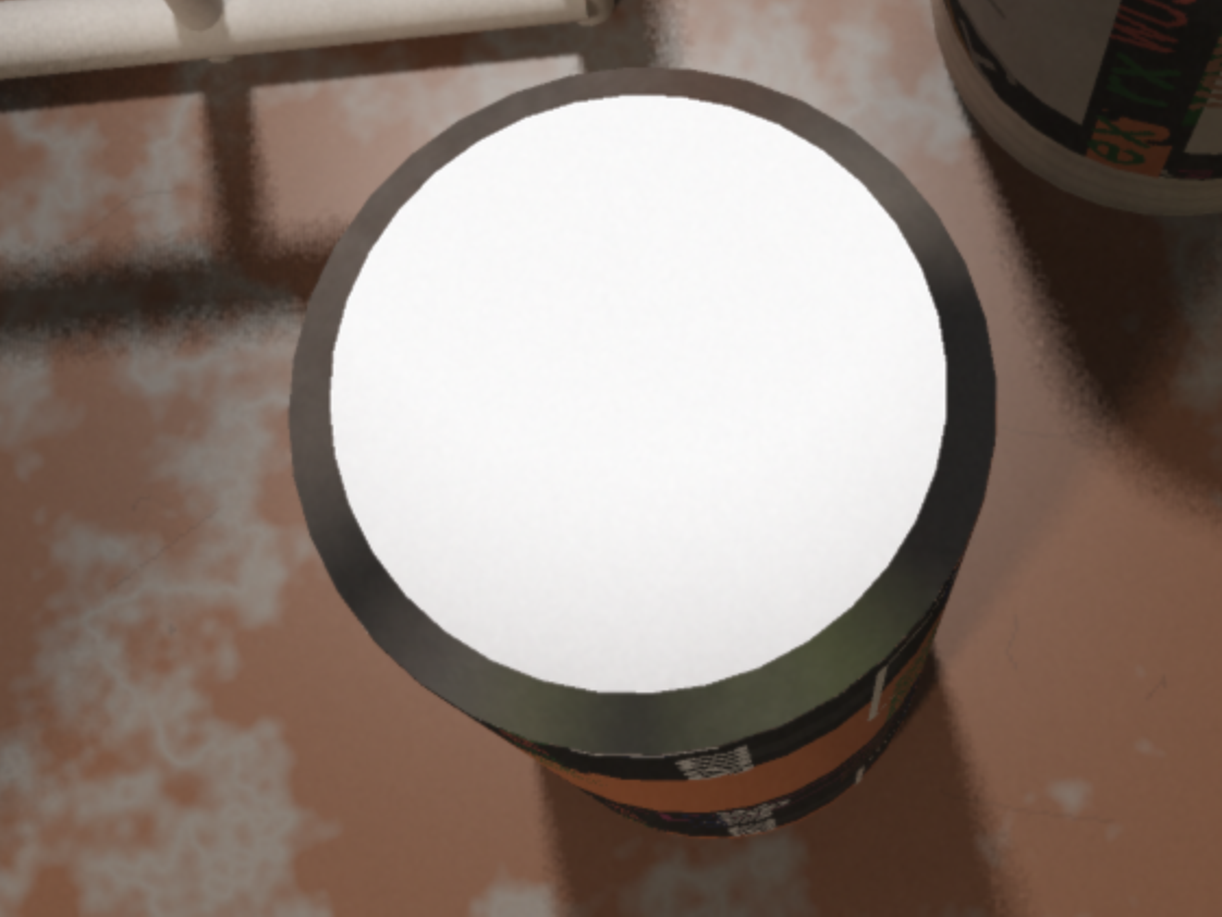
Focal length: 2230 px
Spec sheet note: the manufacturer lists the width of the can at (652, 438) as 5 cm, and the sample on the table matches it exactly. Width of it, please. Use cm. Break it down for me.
Physical span = 5.0 cm (as stated)
No estimate is needed, so the answer is 5.0 cm.
